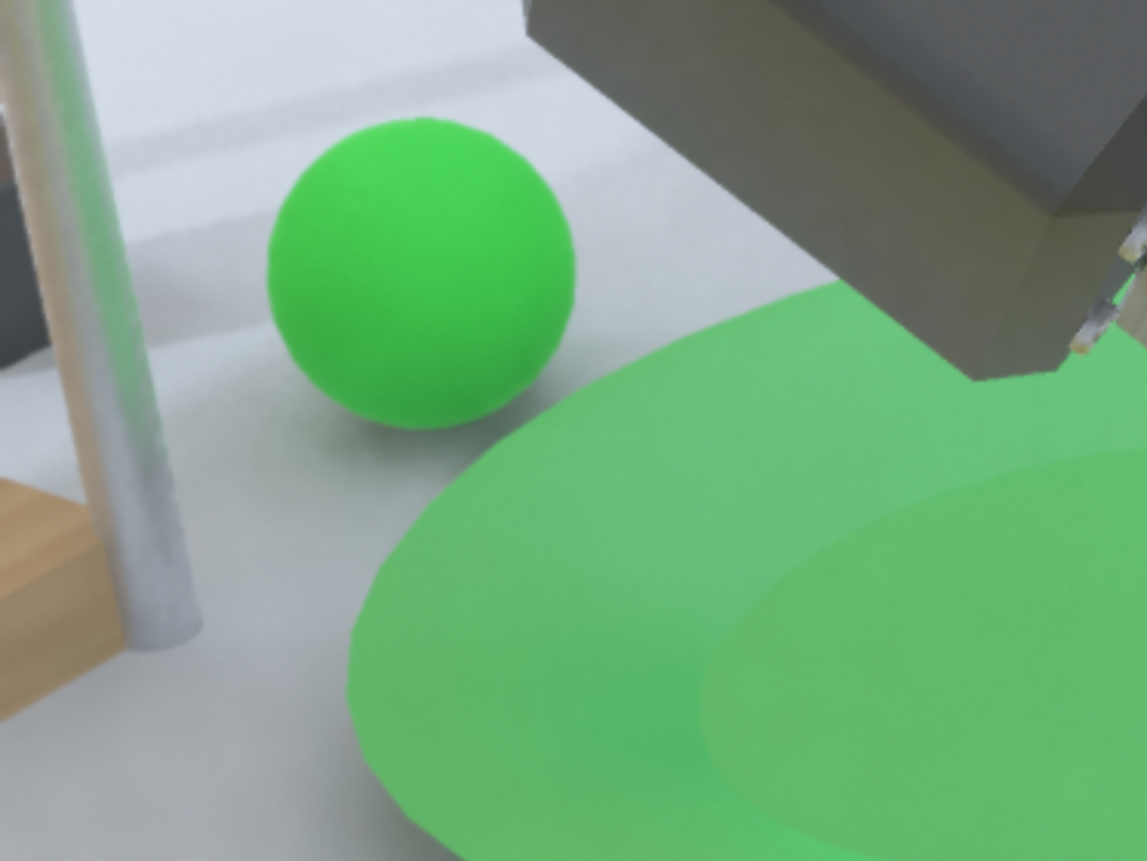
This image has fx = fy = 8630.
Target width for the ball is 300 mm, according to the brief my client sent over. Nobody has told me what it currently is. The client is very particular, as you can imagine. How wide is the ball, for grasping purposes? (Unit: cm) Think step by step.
Distance from the camera: about 109.8 cm
Edges: (274, 224), (566, 321)
Size in the image = sqrt((566 - 274)^2 + (321 - 224)^2) = 308 px
True size = distance from the camera * size in the image / focal length = 109.8 * 308 / 8630 = 3.9 cm
